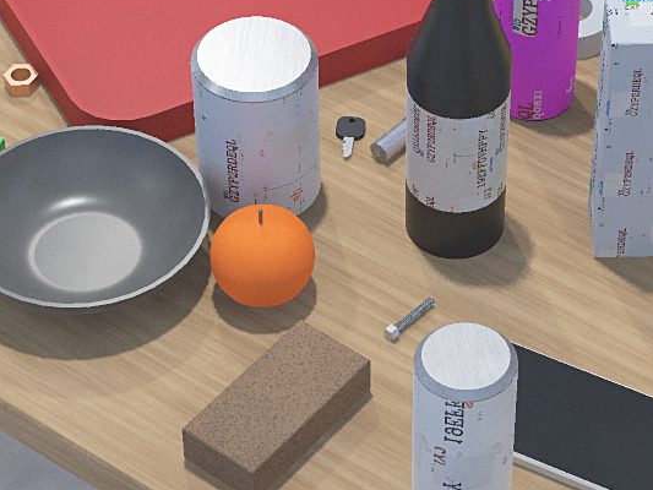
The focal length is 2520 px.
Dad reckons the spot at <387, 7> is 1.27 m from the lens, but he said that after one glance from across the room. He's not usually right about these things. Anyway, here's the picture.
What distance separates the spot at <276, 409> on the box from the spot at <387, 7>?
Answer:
approximately 0.37 m
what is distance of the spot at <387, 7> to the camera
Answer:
approximately 1.66 m
